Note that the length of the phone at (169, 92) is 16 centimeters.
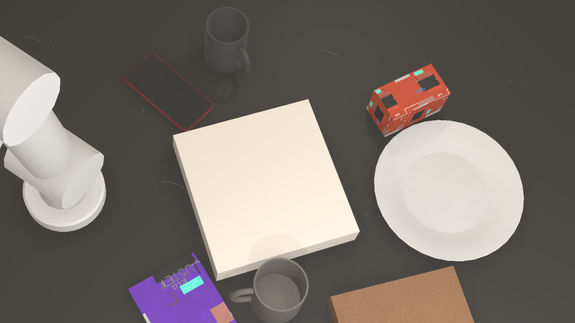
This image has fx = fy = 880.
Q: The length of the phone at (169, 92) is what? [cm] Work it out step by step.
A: True span = 16.0 cm (your figure)
No estimate is needed, so the answer is 16.0 cm.
